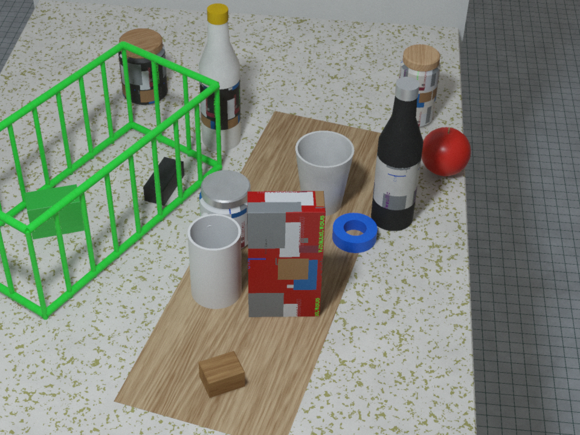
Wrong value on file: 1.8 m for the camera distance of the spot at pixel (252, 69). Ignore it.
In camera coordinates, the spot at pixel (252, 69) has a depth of 1.7 m.
